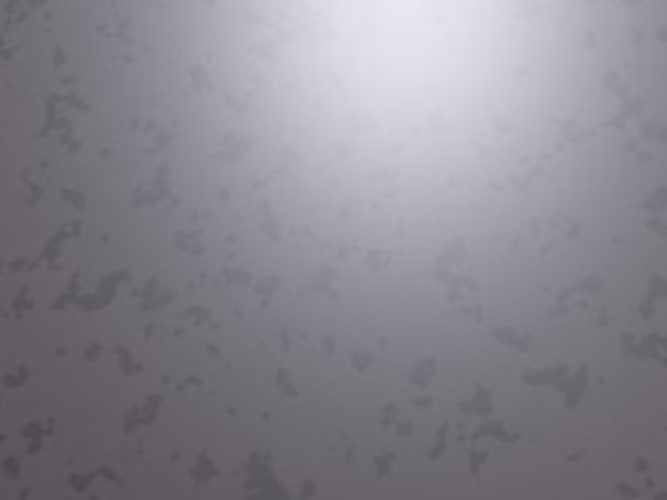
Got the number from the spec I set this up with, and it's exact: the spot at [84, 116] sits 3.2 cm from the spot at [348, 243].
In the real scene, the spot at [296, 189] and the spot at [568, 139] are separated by 2.7 cm, point to point.
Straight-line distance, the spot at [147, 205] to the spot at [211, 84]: 1.6 cm.
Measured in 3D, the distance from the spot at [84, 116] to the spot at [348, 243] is 3.2 cm.
